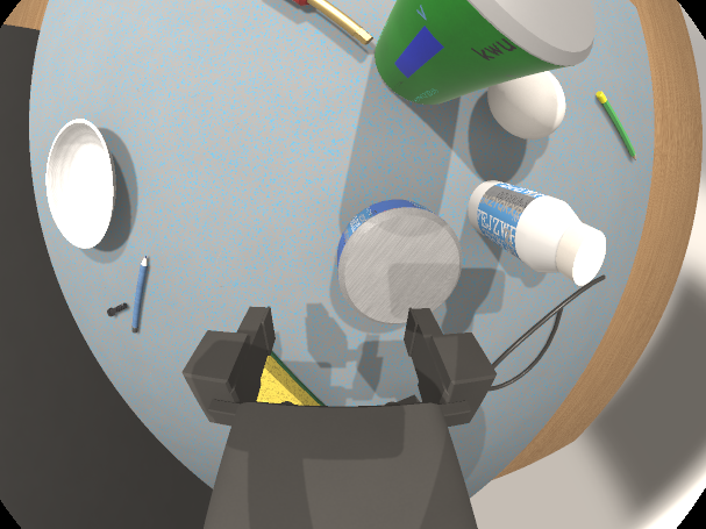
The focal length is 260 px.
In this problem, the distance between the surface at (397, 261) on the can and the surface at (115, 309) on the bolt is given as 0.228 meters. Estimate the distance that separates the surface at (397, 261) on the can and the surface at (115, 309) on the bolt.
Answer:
0.228 meters.
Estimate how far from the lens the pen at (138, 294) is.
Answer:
0.152 meters.
